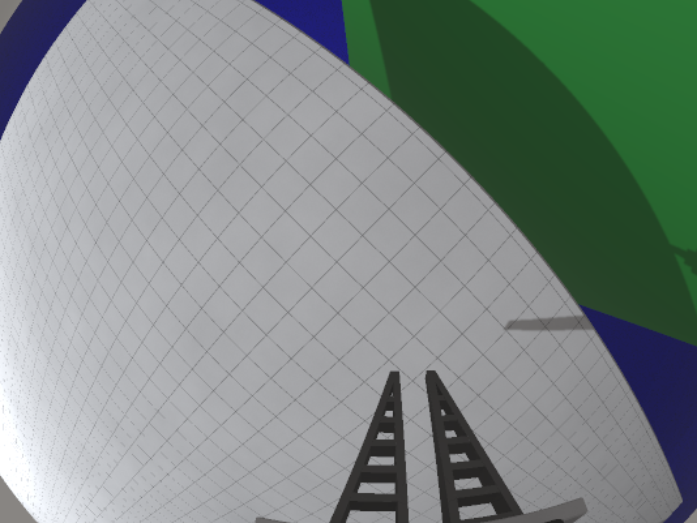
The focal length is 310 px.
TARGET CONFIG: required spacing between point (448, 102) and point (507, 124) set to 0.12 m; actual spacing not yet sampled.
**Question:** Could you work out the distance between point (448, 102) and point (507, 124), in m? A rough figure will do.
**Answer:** 0.16

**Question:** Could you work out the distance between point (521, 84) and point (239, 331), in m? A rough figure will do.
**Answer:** 0.48

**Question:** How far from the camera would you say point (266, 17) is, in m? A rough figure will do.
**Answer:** 0.15

